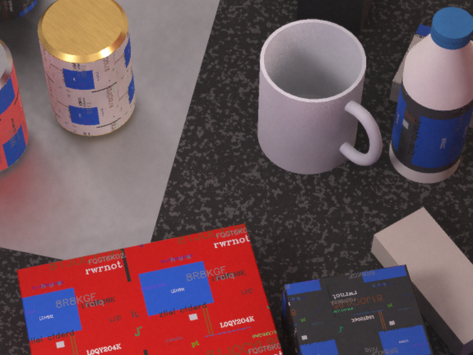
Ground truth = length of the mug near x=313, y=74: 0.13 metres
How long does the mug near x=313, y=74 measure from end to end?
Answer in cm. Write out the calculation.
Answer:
Real size ≈ 13.0 cm, as given
There's nothing to calculate: the length is 13.0 cm.
